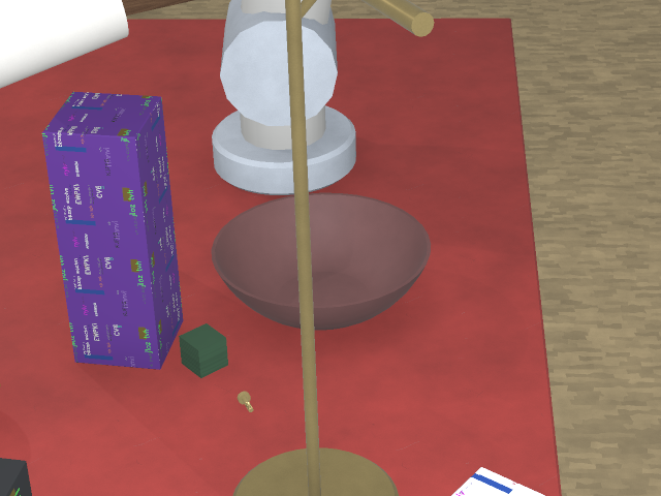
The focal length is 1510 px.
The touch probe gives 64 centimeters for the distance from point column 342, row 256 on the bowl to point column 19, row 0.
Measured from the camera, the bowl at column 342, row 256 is 157.1 centimeters away.
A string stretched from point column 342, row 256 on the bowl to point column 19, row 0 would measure 64 centimeters.
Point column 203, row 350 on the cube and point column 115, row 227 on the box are 14.6 centimeters apart.
